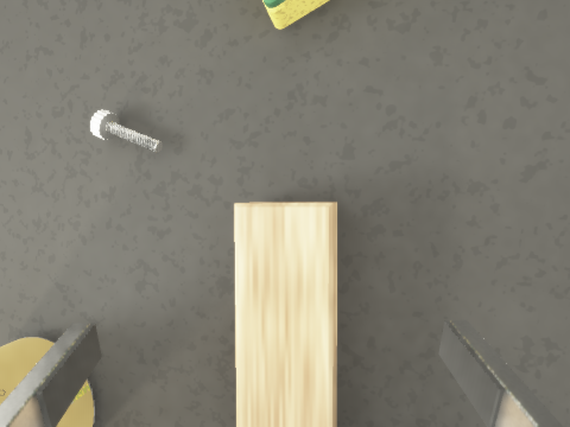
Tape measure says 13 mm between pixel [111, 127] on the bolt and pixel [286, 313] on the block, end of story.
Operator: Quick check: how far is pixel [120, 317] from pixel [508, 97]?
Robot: 21 centimetres.
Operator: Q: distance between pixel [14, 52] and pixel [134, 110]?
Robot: 9 centimetres.
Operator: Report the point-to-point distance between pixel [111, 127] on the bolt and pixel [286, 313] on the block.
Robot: I think there's been a mix-up: it looks like 13 centimetres, not 13 mm.
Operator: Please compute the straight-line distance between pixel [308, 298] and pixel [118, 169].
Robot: 12 centimetres.
